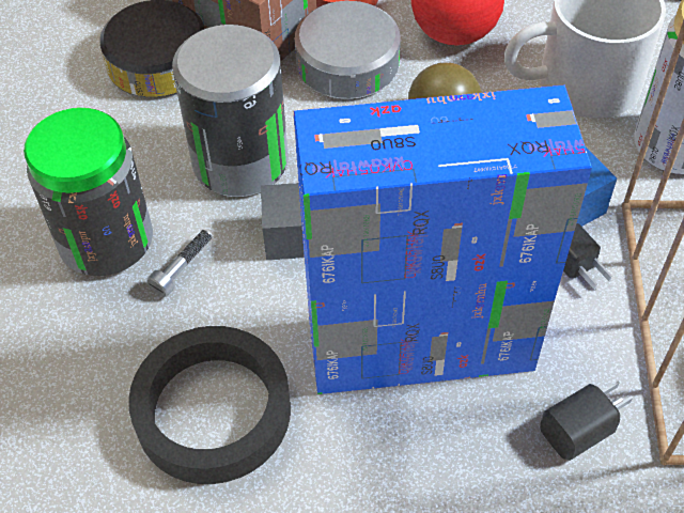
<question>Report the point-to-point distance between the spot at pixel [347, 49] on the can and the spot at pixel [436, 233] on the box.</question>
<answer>about 312 mm</answer>
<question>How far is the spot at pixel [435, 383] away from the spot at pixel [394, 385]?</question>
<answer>about 27 mm</answer>
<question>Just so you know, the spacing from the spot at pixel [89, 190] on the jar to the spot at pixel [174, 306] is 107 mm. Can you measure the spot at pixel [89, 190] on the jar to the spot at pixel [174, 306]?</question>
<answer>107 mm</answer>
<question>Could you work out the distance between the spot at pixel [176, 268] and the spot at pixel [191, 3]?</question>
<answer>about 249 mm</answer>
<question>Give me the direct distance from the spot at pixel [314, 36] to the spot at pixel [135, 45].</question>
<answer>about 143 mm</answer>
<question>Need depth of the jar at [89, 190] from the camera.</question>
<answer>about 668 mm</answer>
